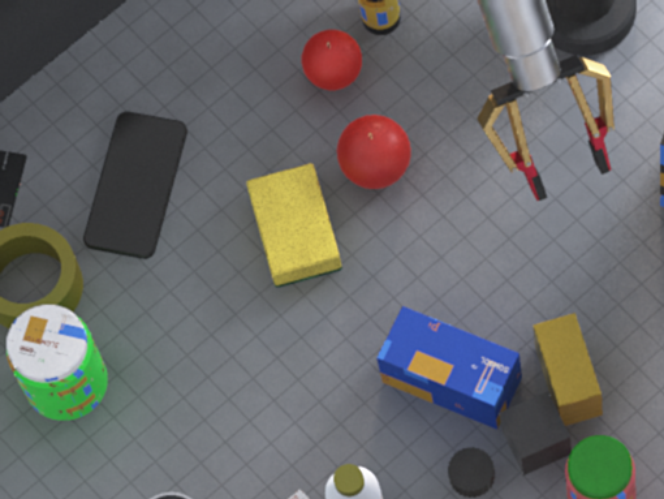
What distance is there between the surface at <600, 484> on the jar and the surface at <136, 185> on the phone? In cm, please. around 63 centimeters
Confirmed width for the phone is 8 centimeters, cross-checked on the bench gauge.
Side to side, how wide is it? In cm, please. 8 centimeters
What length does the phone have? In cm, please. around 16 centimeters
